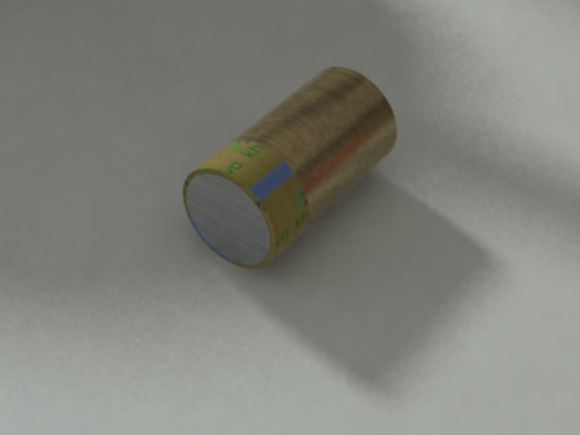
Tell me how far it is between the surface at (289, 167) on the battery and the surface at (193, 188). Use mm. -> 28mm
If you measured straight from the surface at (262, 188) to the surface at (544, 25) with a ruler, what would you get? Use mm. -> 167mm
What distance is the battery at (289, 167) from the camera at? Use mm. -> 328mm
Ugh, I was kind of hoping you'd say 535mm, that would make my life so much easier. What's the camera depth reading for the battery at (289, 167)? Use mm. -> 328mm
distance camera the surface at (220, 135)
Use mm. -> 385mm
